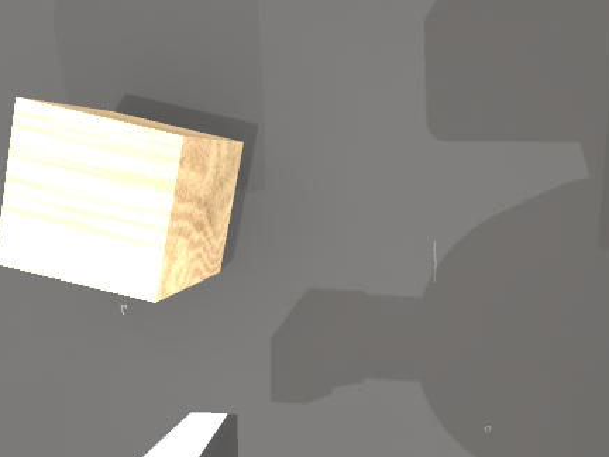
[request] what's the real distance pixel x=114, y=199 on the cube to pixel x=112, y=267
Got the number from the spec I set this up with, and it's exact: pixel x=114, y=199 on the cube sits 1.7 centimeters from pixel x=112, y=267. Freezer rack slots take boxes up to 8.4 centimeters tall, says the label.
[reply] 1.7 centimeters
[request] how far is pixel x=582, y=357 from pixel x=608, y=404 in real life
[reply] Approximately 1.7 centimeters
